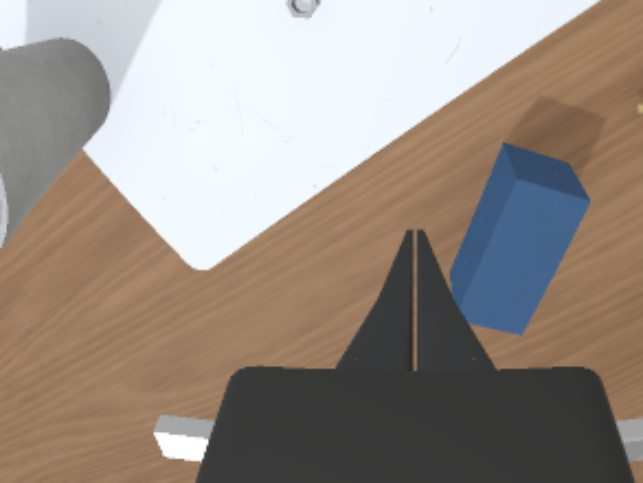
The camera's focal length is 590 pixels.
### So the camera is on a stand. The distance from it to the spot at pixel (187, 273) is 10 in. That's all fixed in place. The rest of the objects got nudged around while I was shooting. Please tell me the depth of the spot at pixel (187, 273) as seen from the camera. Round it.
10 in

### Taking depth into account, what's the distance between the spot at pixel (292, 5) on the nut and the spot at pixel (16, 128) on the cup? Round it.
4 in

